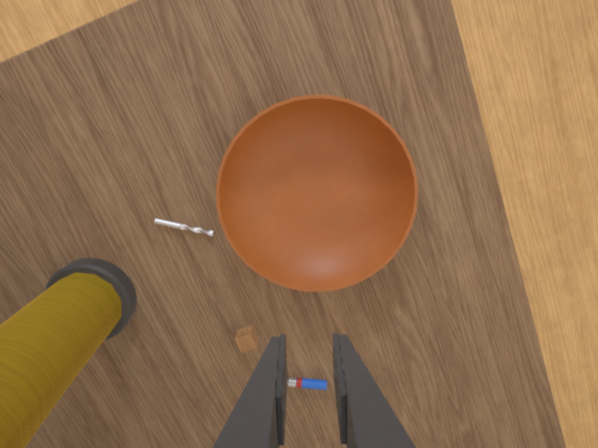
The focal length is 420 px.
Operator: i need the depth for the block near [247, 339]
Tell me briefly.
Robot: 17.6 inches from the camera.
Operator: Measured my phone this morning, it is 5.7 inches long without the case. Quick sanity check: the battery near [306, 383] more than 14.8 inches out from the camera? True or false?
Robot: true
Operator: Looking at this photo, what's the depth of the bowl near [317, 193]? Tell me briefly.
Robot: About 16.4 inches.
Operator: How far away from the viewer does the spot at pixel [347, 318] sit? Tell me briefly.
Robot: Around 18.1 inches.
